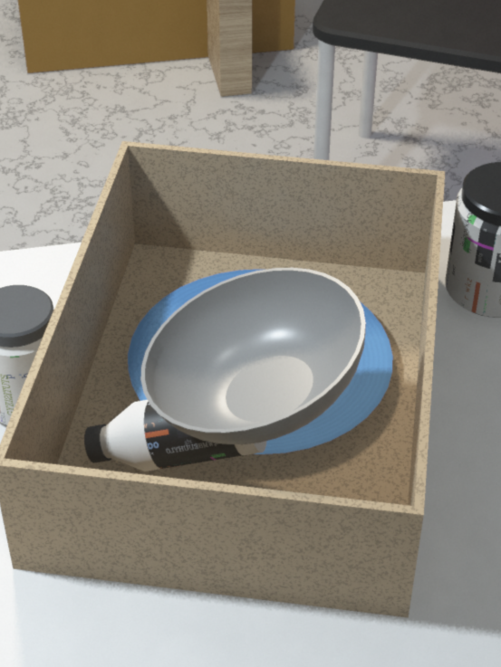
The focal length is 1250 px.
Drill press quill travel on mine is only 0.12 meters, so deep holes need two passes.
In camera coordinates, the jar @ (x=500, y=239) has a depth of 1.099 meters.
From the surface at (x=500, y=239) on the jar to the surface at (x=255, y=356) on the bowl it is 0.26 meters.
